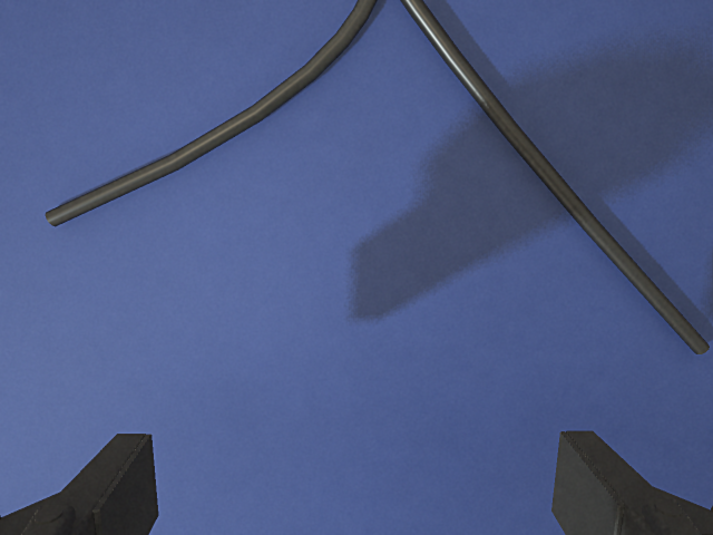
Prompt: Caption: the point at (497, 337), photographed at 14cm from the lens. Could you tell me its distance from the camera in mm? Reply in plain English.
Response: Based on your figure, 140 mm.

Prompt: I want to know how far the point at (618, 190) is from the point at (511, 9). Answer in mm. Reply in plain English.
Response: 54 mm

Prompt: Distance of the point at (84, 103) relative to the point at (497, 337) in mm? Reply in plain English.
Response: Straight line: 124 mm.

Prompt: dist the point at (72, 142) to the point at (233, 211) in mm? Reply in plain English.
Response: I get 43 mm.

